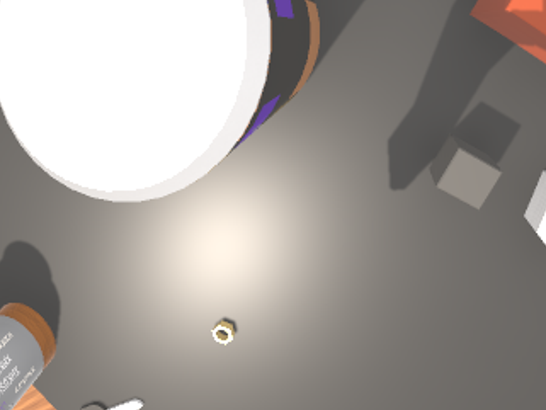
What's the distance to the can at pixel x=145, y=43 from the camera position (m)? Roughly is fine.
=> The can at pixel x=145, y=43 sits about 0.11 m away.
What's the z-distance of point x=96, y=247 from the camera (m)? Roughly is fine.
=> Around 0.26 m.
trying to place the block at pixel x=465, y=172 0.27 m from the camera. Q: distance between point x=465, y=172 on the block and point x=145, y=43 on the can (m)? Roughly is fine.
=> approx 0.13 m
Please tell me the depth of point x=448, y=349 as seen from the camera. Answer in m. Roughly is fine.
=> That's 0.24 m.
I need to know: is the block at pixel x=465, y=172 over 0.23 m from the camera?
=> No
